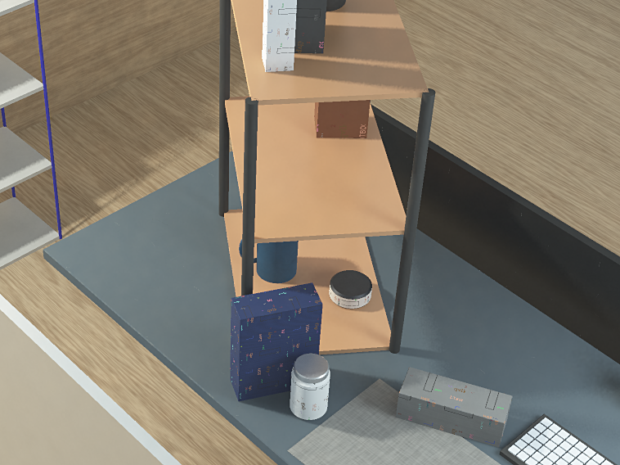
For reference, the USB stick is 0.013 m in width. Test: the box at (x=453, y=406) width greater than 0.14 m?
Nope
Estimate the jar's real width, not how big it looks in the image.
0.07 m
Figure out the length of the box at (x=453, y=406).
0.19 m
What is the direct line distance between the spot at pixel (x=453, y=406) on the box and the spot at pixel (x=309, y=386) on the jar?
0.26 m
